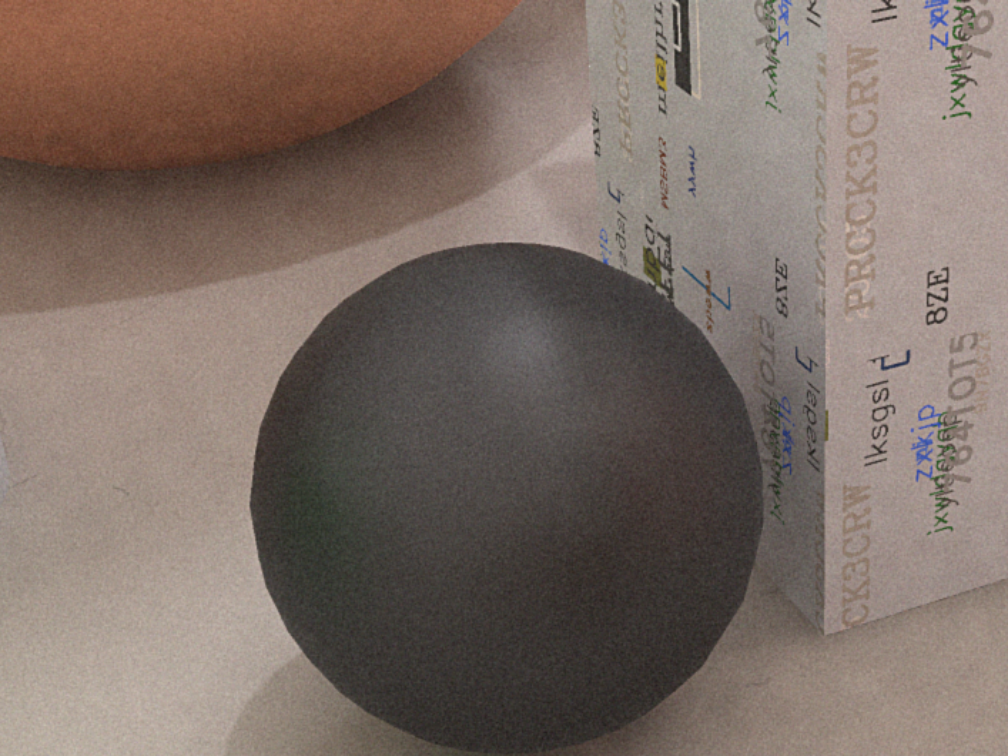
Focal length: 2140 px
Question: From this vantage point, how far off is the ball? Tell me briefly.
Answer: Roughly 211mm.

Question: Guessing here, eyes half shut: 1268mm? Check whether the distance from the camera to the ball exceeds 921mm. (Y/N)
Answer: N

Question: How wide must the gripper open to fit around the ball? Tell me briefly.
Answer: It measures about 54mm.

